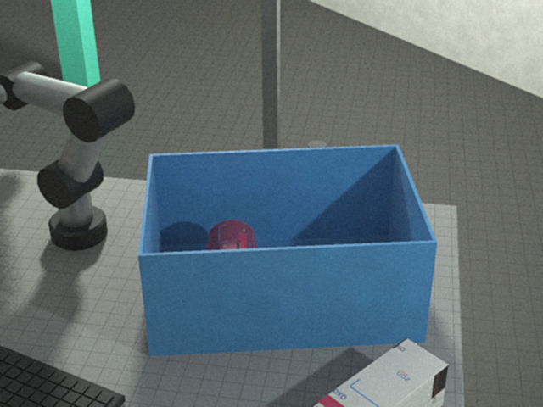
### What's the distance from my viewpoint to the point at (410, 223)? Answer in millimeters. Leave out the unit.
1206

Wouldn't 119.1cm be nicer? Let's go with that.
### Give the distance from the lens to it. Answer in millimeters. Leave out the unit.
1206

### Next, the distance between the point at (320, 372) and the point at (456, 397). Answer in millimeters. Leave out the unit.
178

